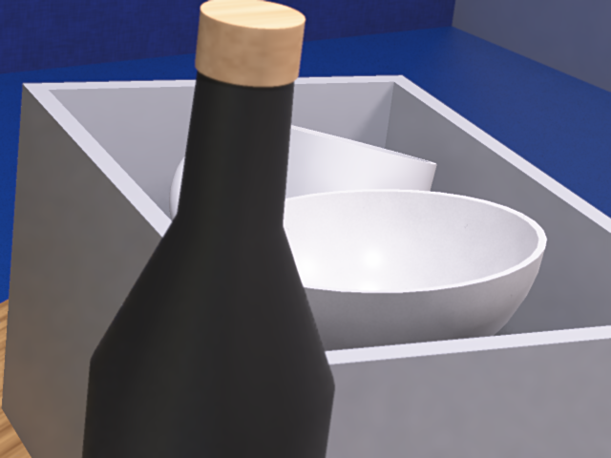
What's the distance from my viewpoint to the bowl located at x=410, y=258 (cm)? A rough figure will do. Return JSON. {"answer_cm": 82}
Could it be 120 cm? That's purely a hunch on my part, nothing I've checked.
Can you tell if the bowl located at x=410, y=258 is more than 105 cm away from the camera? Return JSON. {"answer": false}
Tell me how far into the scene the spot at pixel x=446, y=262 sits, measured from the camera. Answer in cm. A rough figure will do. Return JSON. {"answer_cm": 81}
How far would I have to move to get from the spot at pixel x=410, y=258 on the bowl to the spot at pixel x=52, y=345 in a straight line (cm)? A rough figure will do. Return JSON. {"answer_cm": 17}
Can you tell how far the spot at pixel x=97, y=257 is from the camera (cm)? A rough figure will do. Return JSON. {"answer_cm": 79}
